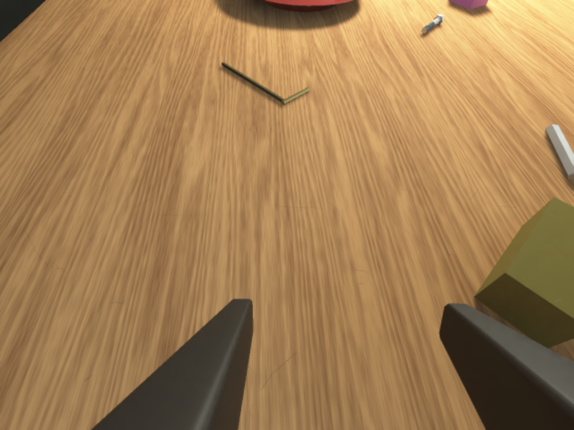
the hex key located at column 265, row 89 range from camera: 26.4 centimetres
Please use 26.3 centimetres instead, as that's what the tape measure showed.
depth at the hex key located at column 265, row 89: 26.3 centimetres
